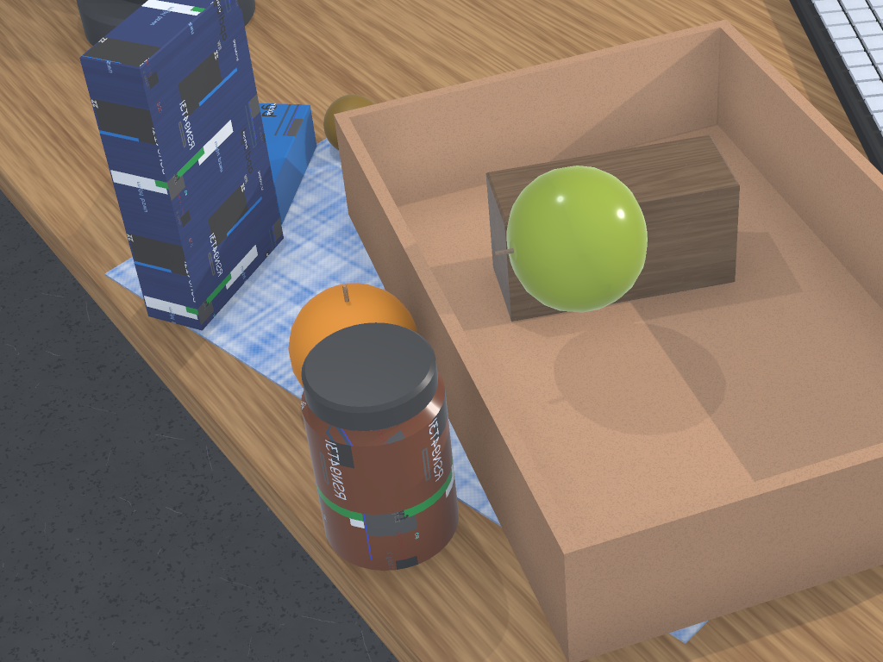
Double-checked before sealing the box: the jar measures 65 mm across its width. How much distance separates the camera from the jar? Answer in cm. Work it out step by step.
Physical size ≈ 6.5 cm, as given
Edges: (311, 456), (449, 436)
Apparent size = √((449 - 311)² + (456 - 436)²) = 139 px
Focal length ≈ 1540 px
Distance = focal length · physical size / apparent size = 1540 · 6.5 / 139 = 72.0 cm
